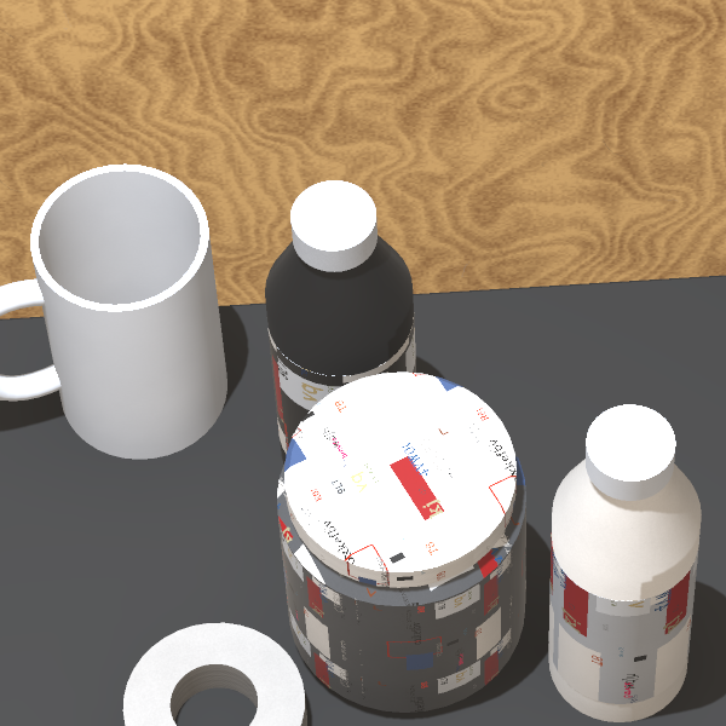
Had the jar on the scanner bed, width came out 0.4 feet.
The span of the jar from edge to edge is 0.4 feet.
